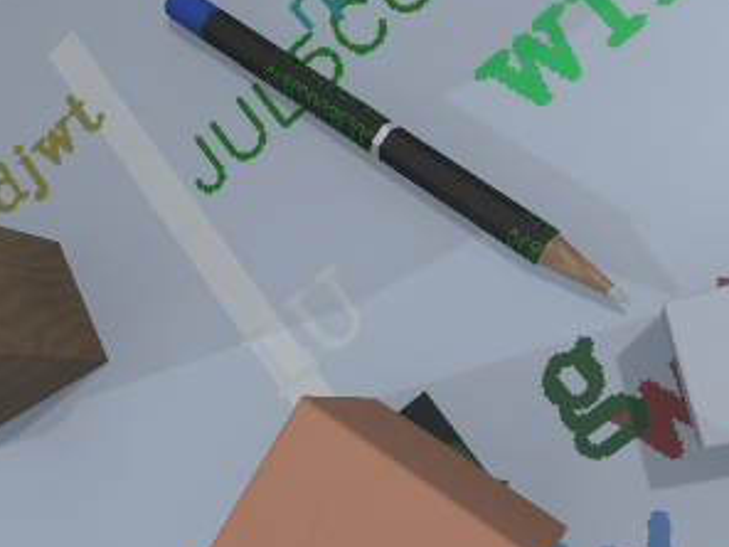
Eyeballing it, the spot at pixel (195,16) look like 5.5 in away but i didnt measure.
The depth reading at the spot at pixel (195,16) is 8.9 in.
